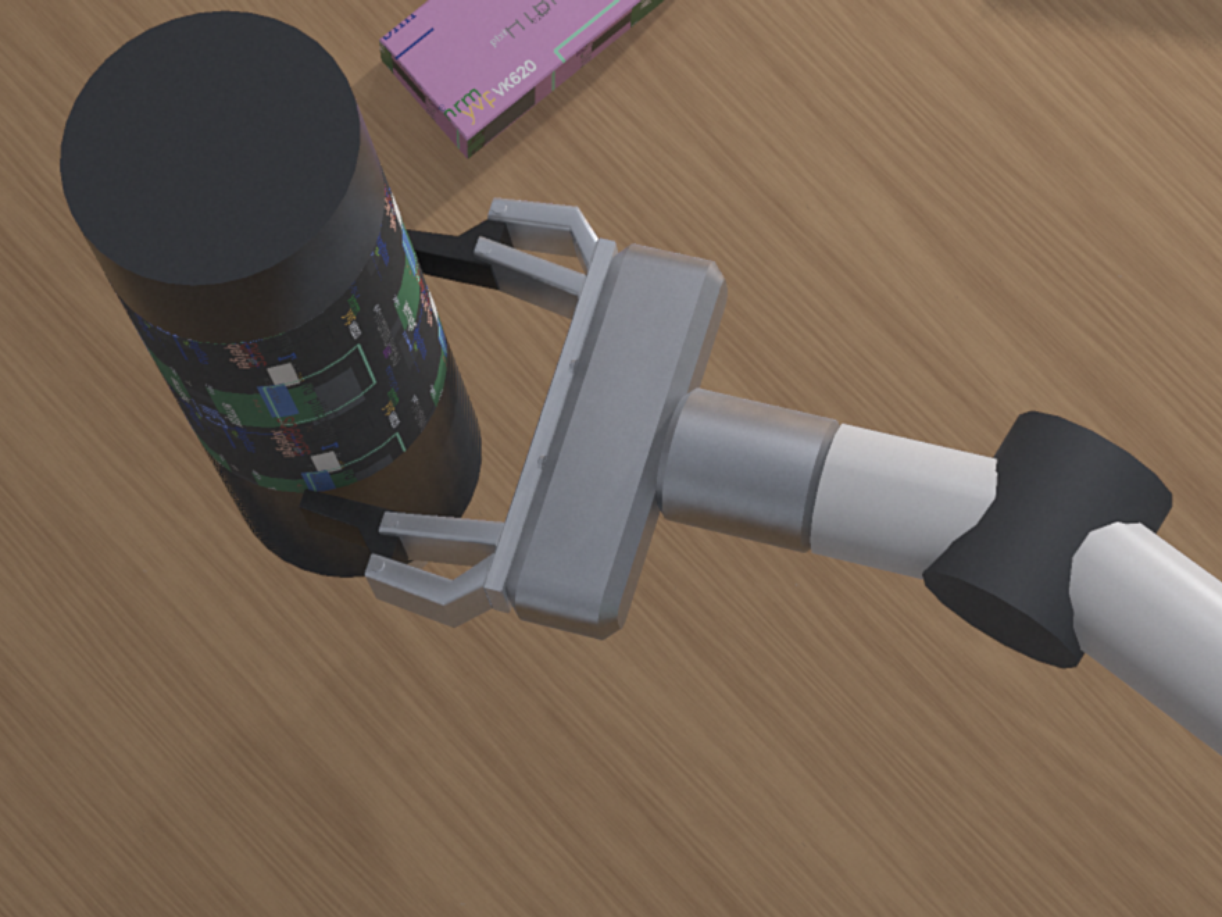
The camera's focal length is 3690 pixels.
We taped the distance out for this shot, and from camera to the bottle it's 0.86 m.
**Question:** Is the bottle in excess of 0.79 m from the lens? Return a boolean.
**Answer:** true

